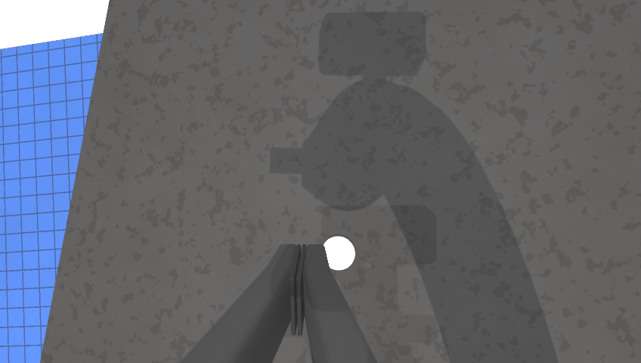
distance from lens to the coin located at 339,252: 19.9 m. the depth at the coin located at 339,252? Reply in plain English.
It looks closer to 19.9 centimeters, so I'd double-check that 19.9 m.
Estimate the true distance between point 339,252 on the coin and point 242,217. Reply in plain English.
Just about 7.5 centimeters.
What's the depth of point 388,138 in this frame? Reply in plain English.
Close to 20.1 centimeters.
